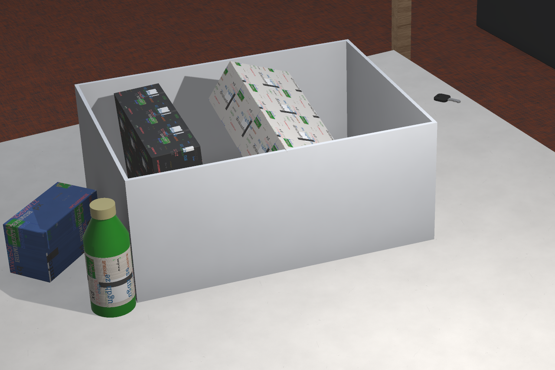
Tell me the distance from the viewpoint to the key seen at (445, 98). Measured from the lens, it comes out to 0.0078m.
That 0.0078m doesn't fit this picture. I'd estimate 2.09m.

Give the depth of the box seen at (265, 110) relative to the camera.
1.64m

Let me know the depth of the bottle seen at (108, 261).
1.54m

